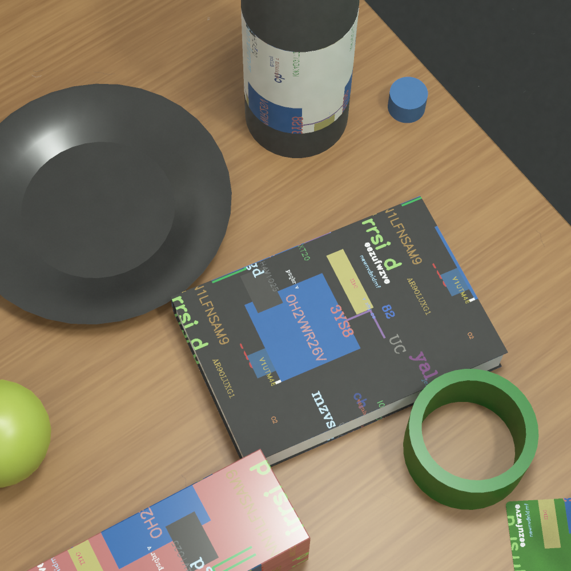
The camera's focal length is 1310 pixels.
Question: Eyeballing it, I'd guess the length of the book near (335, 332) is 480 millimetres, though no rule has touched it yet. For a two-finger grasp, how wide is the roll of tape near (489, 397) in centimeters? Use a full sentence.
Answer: The roll of tape near (489, 397) has a width of 9.2 centimeters.

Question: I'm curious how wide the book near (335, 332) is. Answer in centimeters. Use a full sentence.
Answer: In reality, the book near (335, 332) is 15 centimeters wide.

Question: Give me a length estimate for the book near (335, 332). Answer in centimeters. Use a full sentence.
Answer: The overall length of the book near (335, 332) works out to 21.9 centimeters.

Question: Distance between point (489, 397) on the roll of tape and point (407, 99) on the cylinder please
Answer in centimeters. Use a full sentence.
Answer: The 3D distance between point (489, 397) on the roll of tape and point (407, 99) on the cylinder comes to 26.9 centimeters.

